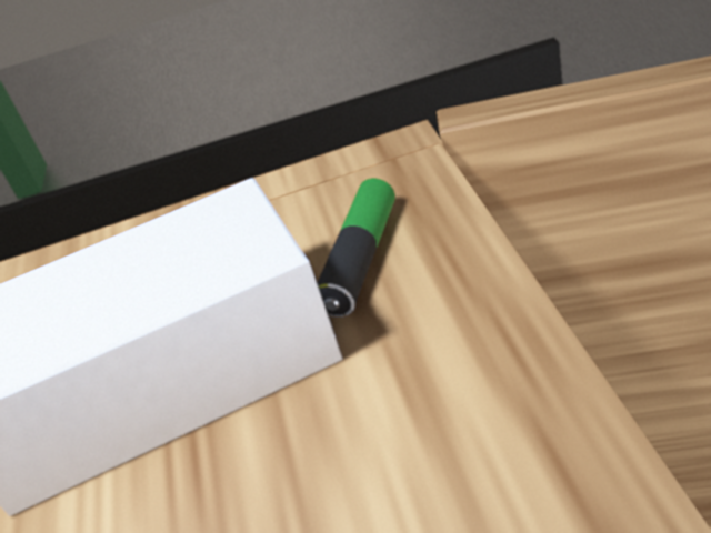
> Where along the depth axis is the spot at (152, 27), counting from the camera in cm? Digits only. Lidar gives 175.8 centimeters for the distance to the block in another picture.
450.6
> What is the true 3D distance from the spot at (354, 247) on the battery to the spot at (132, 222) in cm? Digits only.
8.6
